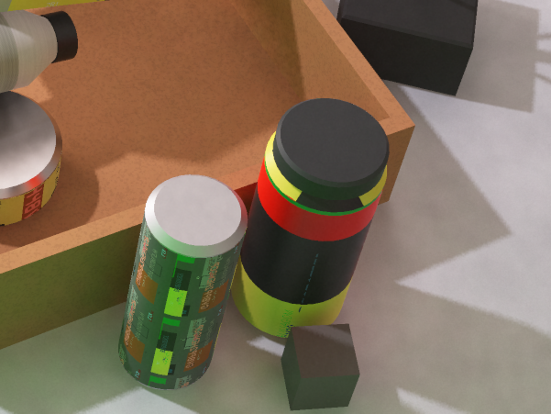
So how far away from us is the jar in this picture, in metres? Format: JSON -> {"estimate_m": 0.935}
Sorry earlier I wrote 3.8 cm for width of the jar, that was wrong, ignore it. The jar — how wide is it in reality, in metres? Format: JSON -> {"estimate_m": 0.065}
